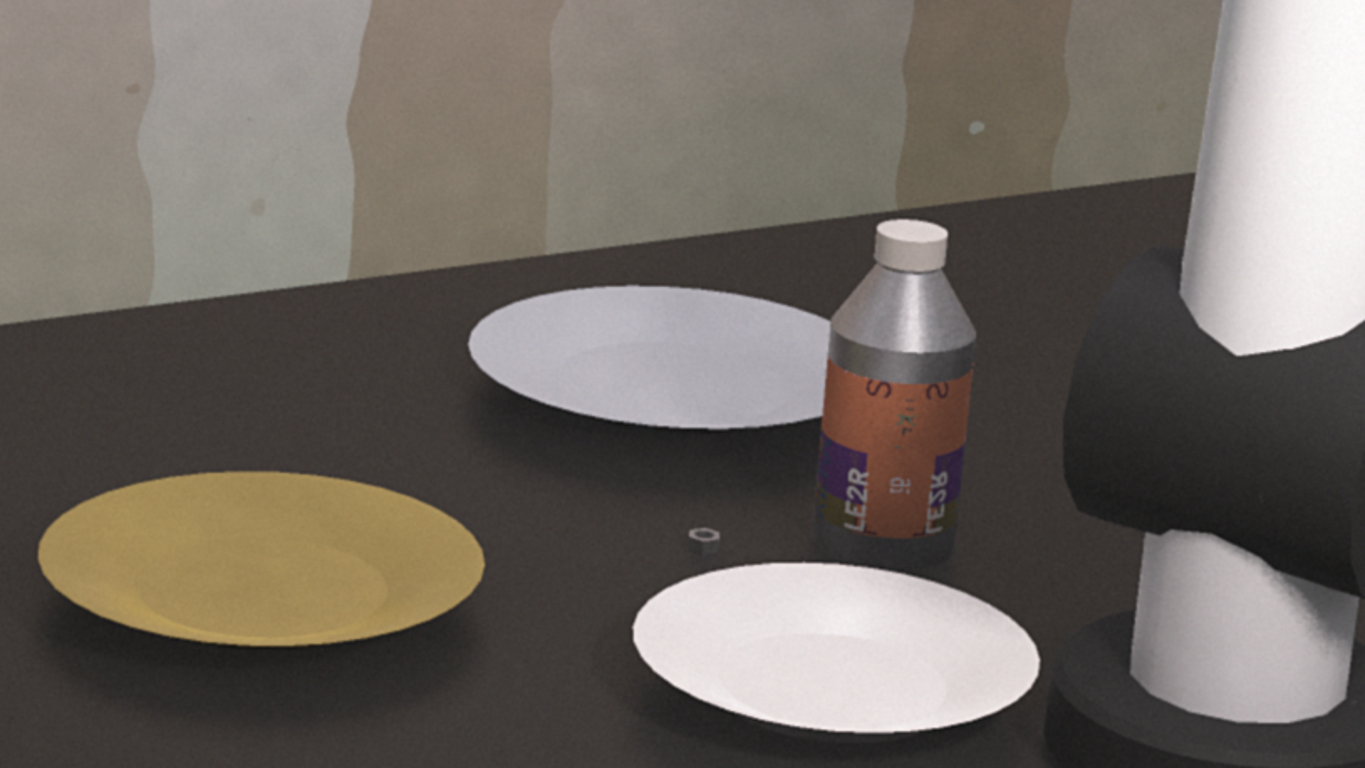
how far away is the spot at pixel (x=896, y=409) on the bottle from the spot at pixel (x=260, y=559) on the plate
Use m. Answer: around 0.27 meters
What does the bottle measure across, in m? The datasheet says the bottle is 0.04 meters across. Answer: 0.04 meters
